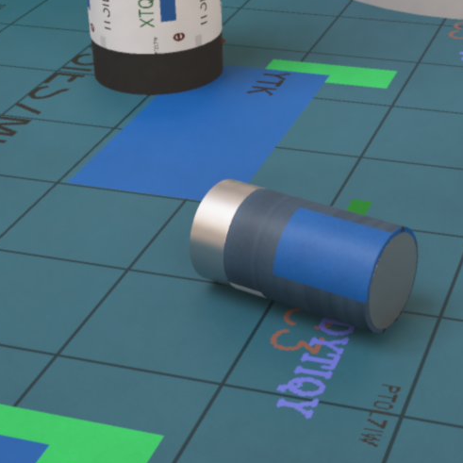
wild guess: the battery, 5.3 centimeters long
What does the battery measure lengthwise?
My estimate is 5.5 centimeters.

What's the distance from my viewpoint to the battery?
29.3 centimeters, roughly.

